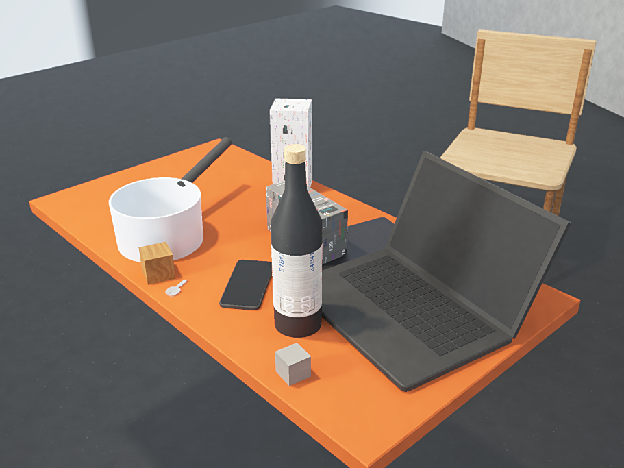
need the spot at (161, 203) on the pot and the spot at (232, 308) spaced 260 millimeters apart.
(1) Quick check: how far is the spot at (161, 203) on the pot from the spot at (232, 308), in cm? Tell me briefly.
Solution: Looks like 35.3 centimetres.
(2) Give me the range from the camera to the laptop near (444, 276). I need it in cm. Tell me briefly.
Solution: Approximately 115.4 centimetres.
